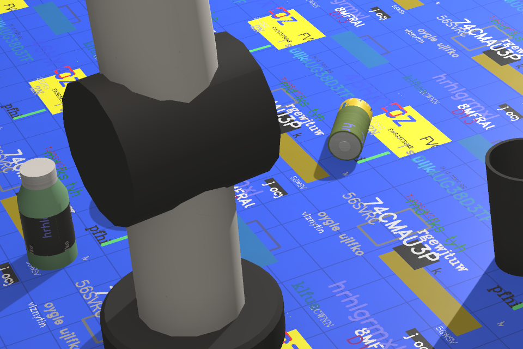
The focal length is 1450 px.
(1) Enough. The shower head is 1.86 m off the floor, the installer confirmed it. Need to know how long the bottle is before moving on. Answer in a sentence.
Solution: The overall length of the bottle works out to 0.1 m.
